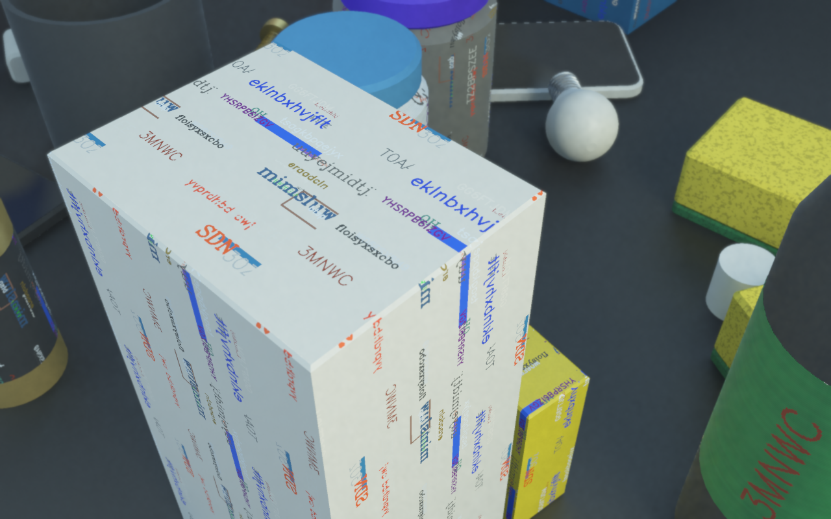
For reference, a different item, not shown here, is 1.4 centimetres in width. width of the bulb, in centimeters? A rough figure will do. 3 centimetres
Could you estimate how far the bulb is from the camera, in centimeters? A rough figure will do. 43 centimetres
